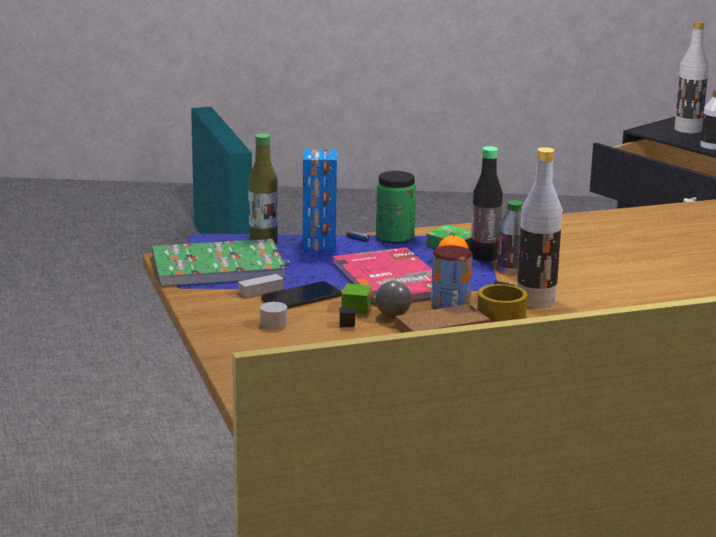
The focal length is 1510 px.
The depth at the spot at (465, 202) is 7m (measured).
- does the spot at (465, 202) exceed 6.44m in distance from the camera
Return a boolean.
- True
